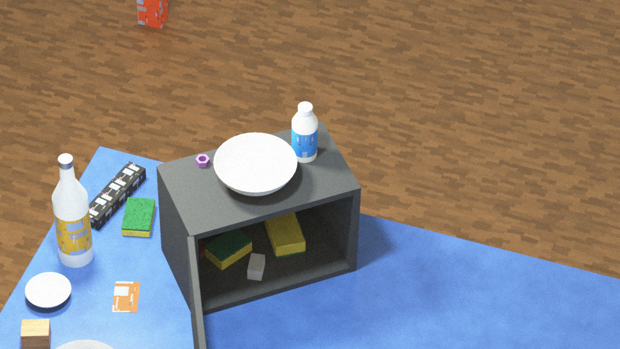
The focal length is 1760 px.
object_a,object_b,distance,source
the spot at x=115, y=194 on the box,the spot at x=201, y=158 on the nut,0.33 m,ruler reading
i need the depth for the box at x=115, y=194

3.96 m

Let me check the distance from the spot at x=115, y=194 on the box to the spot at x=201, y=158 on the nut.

0.33 m

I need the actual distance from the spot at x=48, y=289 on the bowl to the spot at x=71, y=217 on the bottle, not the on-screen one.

0.18 m

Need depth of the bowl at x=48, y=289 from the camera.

3.8 m

